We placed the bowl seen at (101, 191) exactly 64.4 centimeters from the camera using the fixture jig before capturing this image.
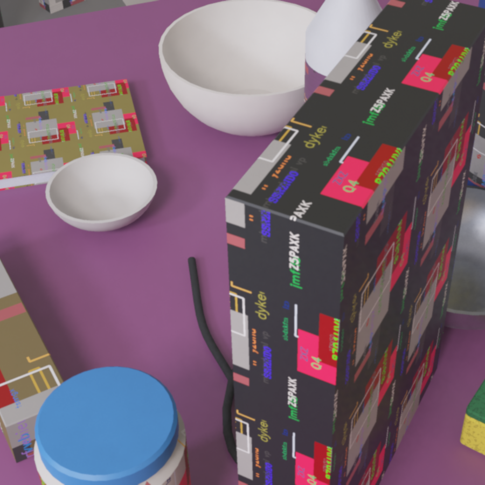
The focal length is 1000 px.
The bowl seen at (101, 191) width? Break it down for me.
Distance = 64.4 cm (as stated)
Edge pixels: (46, 192), (154, 192)
Apparent size = 154 - 46 = 108 px
Real size = distance * apparent size / focal length = 64.4 * 108 / 1000 = 7.0 cm
